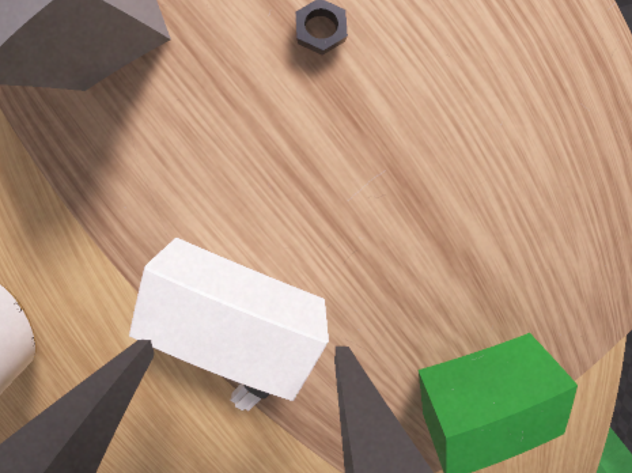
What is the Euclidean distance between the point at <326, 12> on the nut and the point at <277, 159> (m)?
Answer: approximately 0.064 m
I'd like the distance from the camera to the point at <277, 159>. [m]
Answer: approximately 0.144 m
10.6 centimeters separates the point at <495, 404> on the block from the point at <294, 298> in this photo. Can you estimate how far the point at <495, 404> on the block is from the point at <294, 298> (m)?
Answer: 0.106 m
